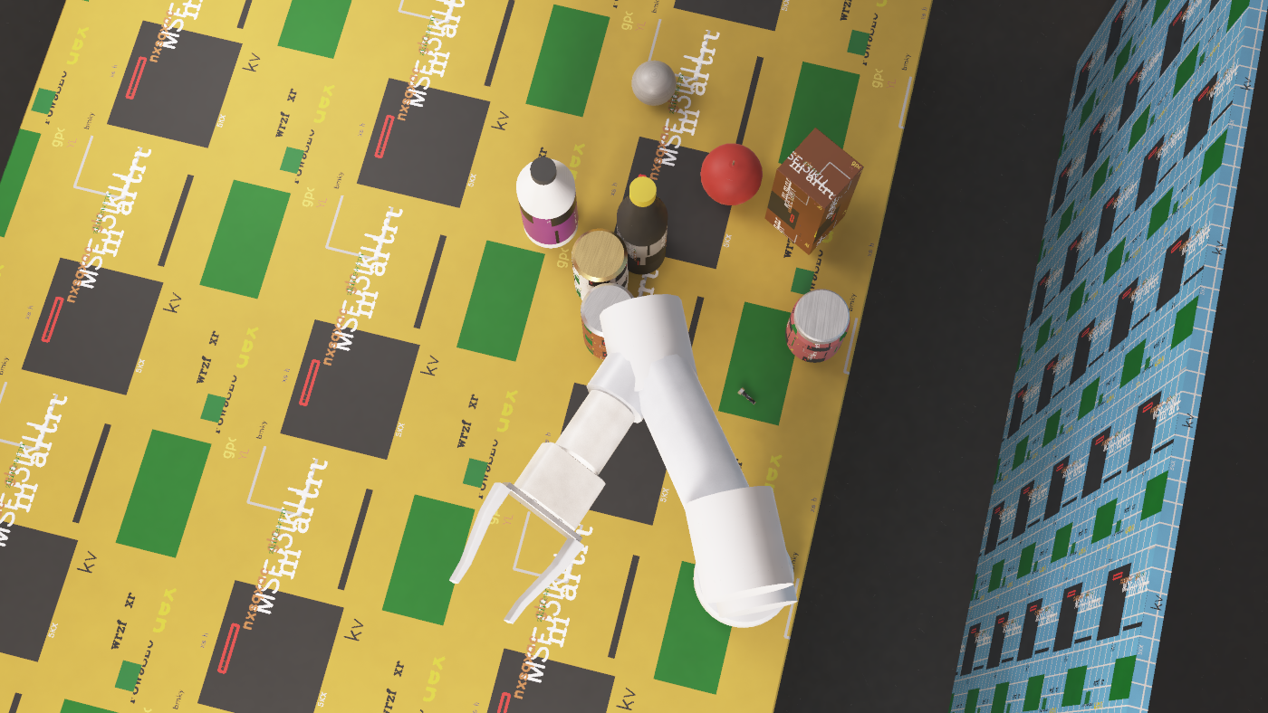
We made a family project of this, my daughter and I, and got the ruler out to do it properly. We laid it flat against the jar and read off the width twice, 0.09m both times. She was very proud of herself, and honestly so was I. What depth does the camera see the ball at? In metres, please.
around 2.72m

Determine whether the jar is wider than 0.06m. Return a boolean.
true

